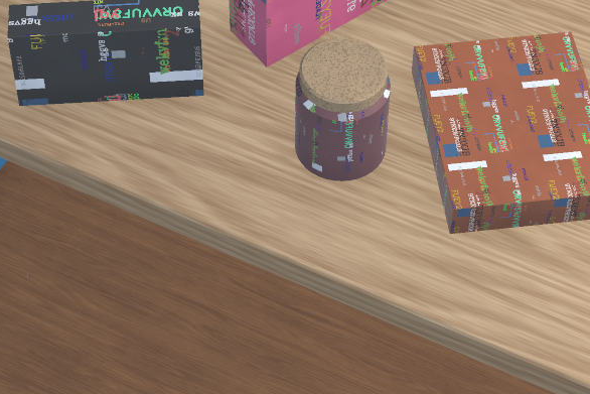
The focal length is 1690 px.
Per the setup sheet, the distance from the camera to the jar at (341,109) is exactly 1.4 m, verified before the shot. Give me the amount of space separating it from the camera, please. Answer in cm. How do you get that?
Depth = 140.0 cm (given)
So the depth is 140.0 cm.
